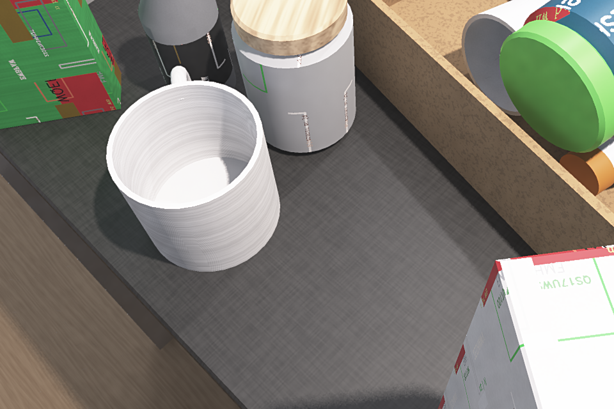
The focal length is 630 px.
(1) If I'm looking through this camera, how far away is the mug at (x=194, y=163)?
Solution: 0.43 m
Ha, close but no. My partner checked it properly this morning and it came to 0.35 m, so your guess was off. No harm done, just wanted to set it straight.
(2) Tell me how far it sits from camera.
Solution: 0.35 m
